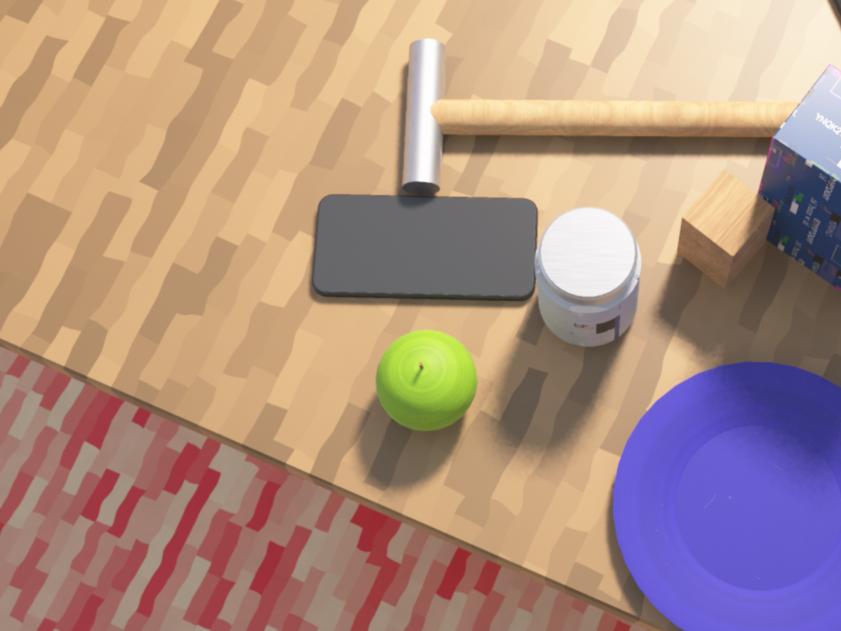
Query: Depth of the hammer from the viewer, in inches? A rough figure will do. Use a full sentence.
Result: Relative to the camera, the hammer sits at a depth of 44 in.
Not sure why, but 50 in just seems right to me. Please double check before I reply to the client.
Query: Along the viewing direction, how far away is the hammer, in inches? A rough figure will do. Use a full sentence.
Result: In camera coordinates, the hammer has a depth of 44 in.
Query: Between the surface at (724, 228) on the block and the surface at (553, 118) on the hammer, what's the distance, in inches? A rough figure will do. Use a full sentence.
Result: The vector from the surface at (724, 228) on the block to the surface at (553, 118) on the hammer has a length of 6 in.
